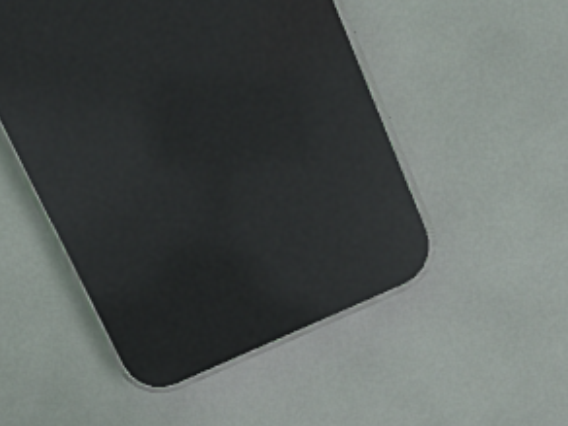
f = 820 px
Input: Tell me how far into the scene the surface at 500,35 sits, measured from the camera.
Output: roughly 18.3 cm
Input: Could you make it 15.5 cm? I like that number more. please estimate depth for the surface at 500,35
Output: roughly 18.3 cm
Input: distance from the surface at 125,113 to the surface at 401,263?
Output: roughly 6.6 cm
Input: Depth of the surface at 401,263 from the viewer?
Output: roughly 17.8 cm
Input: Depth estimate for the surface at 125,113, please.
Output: roughly 17.1 cm
